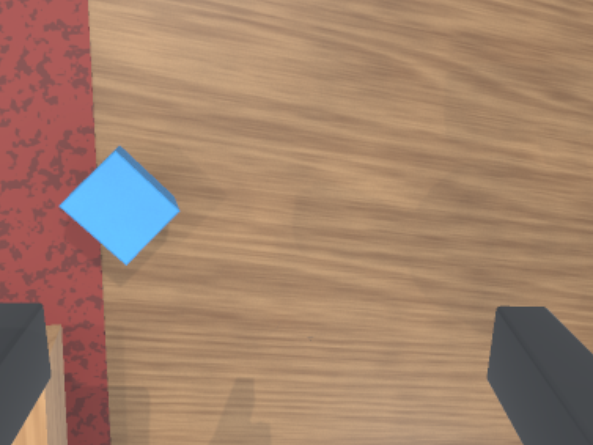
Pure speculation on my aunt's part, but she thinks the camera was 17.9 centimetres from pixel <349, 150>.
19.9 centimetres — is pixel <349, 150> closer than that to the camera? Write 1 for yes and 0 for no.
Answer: 0
